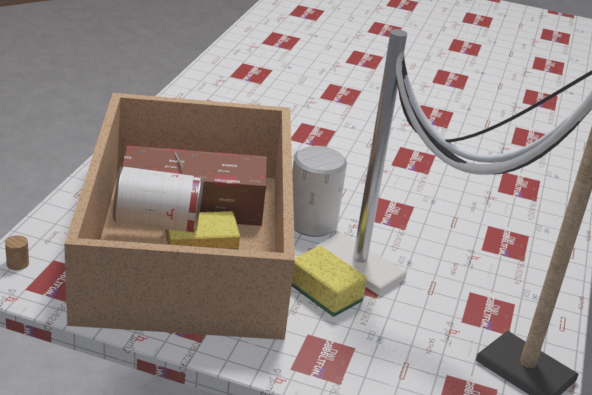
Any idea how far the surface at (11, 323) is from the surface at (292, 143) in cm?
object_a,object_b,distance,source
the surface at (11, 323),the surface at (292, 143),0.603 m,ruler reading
60.3 centimetres
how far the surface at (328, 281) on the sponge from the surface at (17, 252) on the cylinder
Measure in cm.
around 40.4 centimetres
